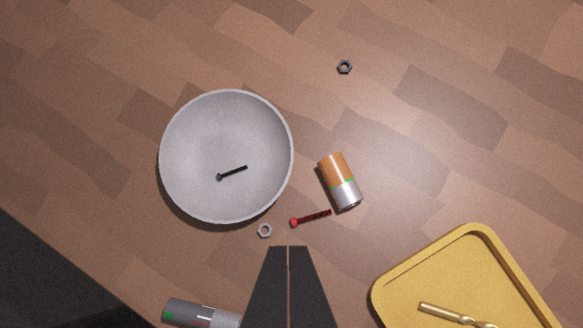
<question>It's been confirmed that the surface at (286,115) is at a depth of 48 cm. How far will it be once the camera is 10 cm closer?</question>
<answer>38 cm</answer>
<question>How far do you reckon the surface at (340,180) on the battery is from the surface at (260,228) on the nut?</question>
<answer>~9.8 cm</answer>
